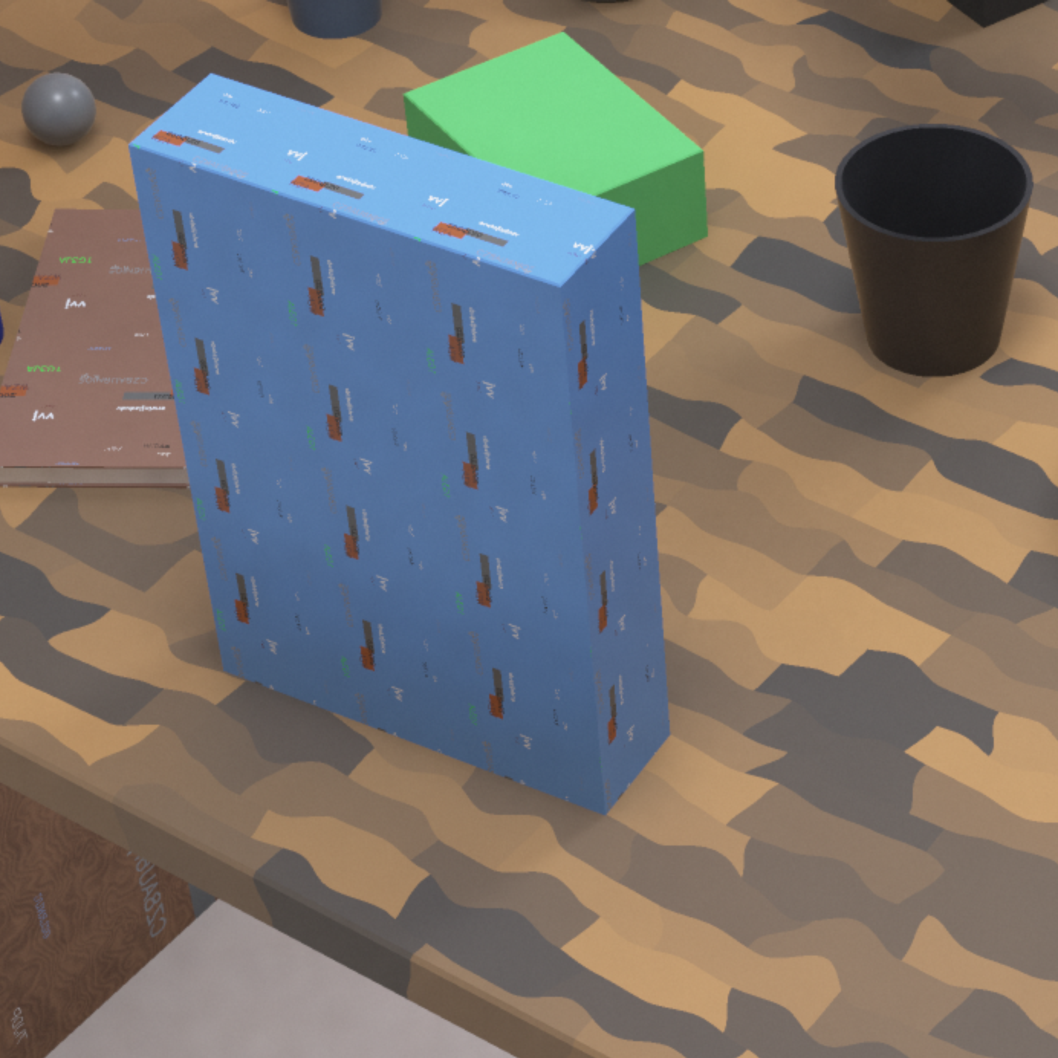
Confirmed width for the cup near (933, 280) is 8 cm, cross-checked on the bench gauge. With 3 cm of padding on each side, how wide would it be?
14 cm
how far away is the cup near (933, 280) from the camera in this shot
about 164 cm
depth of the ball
about 178 cm
